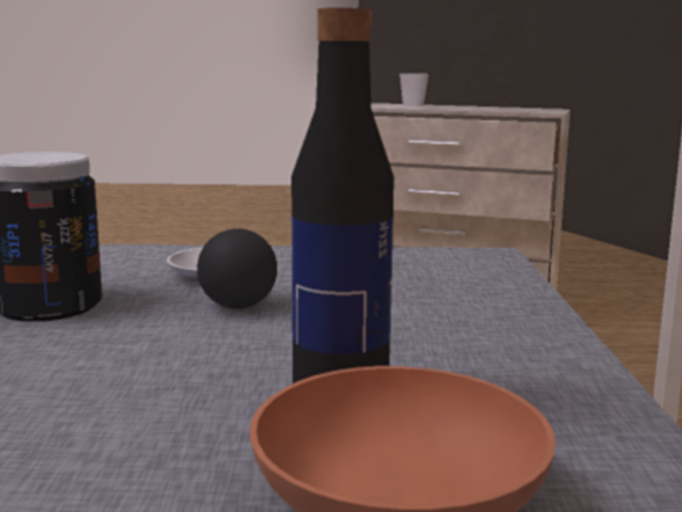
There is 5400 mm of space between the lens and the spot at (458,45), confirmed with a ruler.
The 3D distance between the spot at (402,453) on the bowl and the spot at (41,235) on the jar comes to 414 mm.
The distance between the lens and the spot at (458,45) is 5400 mm.
